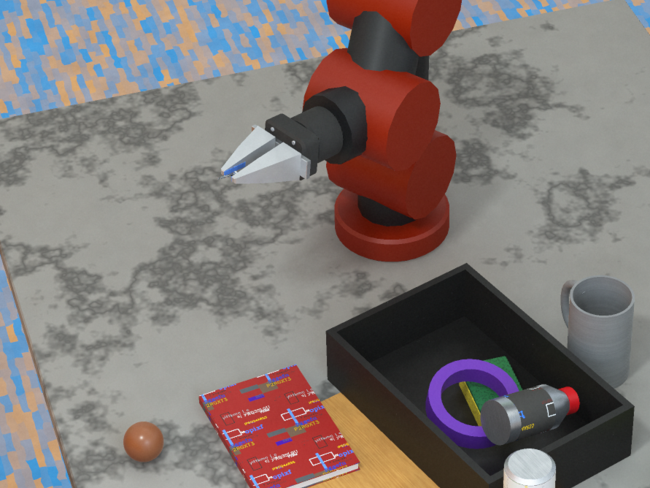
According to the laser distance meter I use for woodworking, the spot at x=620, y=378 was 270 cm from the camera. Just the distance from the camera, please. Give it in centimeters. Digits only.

270

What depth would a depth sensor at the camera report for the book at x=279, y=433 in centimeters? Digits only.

265

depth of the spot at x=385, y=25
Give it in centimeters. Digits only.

268

